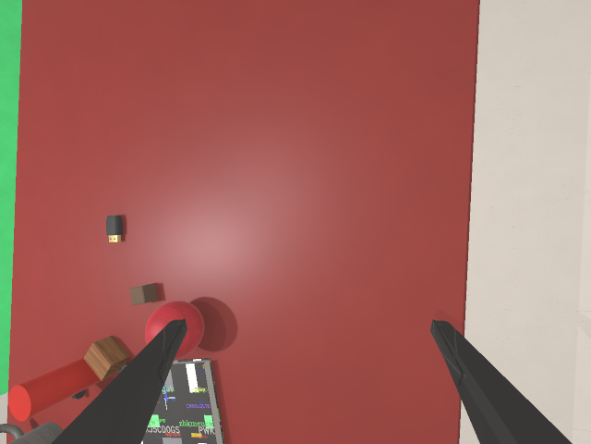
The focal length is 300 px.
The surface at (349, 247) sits 0.279 m from the camera.
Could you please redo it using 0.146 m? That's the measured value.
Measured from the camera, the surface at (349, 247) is 0.146 m away.
